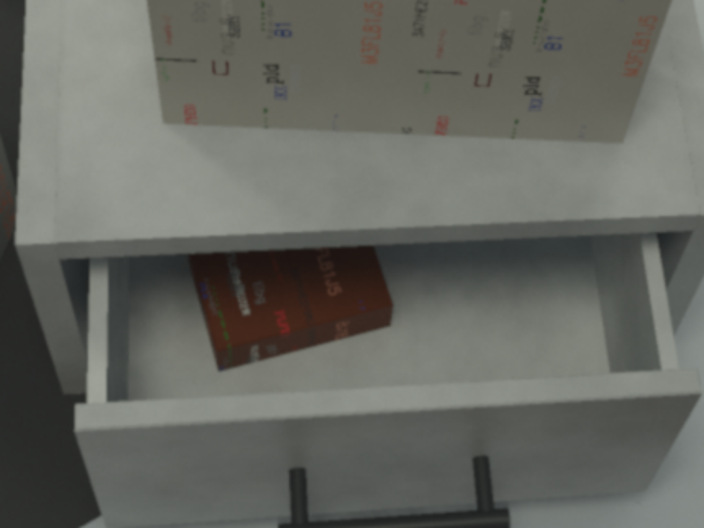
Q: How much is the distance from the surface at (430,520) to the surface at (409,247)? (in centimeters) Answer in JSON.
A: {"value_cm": 18.7}
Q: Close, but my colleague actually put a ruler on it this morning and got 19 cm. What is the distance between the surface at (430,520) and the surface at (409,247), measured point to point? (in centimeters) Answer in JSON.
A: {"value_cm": 19}
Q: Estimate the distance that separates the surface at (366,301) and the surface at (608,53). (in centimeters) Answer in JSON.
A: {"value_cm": 22.5}
